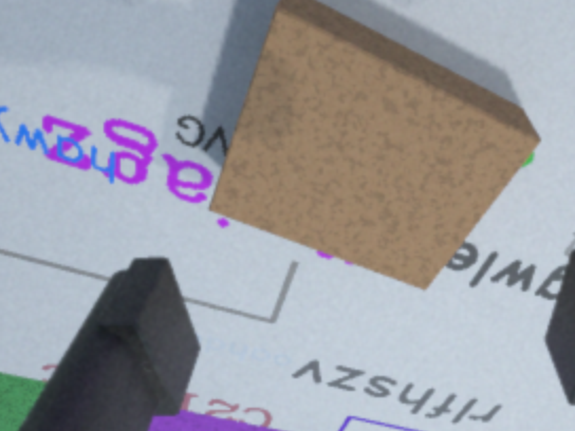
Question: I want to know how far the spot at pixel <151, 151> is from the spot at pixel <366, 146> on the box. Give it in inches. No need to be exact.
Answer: 3

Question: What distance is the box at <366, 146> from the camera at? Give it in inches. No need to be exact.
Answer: 6

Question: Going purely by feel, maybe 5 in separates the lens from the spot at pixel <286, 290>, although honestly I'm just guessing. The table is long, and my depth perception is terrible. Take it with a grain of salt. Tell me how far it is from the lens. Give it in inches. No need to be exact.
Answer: 9

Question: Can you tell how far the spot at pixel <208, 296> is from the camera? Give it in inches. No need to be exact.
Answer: 10

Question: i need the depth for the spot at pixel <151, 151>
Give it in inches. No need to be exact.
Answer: 8

